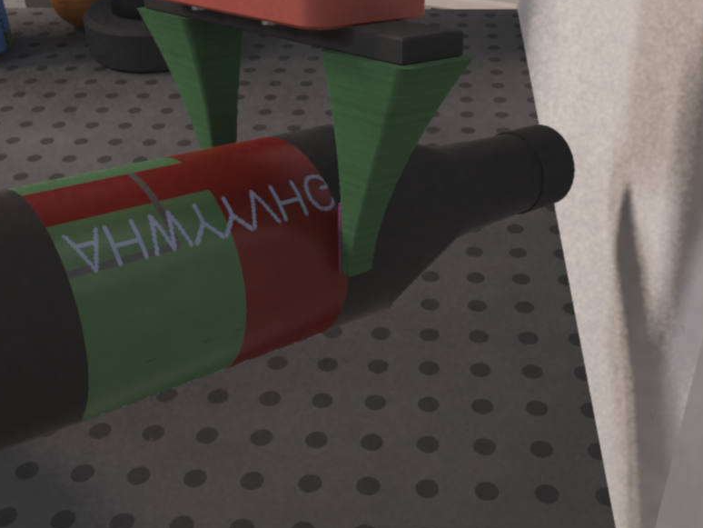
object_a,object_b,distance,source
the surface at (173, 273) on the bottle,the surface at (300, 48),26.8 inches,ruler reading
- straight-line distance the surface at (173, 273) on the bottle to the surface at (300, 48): 26.8 inches
